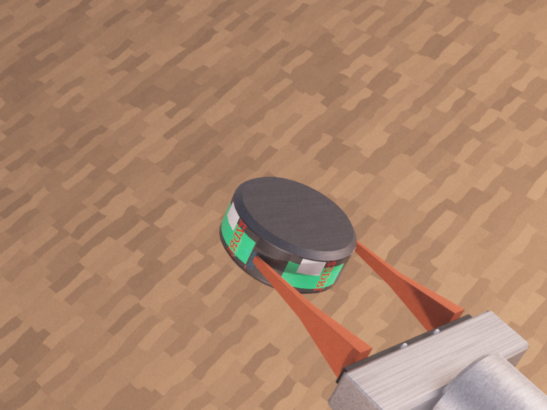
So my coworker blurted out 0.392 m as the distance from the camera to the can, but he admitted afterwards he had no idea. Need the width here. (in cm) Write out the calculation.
Distance from the camera ~ 62.7 cm
Endpoints: (228, 206), (345, 264)
Size in pixels = sqrt((345 - 228)**2 + (264 - 206)**2) = 131 px
Focal length ~ 1000 px
Actual size = distance from the camera * size in pixels / focal length = 62.7 * 131 / 1000 = 8.2 cm
